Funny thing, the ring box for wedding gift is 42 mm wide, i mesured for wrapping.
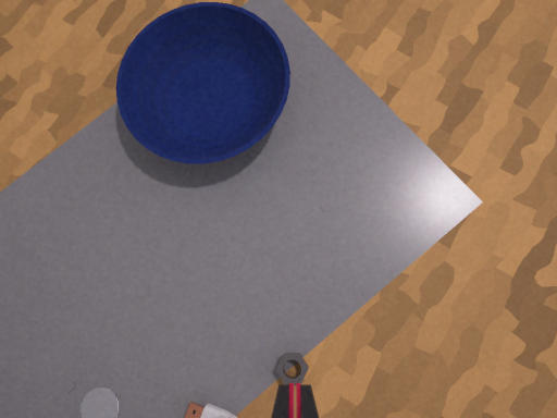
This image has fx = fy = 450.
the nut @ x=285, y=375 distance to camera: 255 mm
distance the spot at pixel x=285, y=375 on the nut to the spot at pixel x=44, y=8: 310 mm
